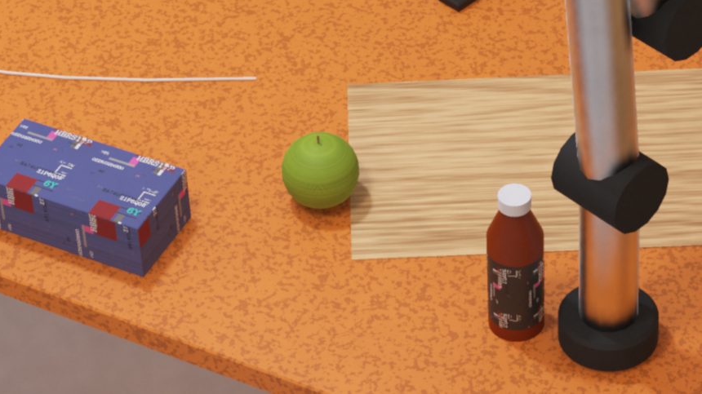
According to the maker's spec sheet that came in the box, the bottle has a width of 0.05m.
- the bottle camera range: 2.64m.
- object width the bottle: 0.05m.
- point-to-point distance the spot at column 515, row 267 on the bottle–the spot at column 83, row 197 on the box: 0.42m.
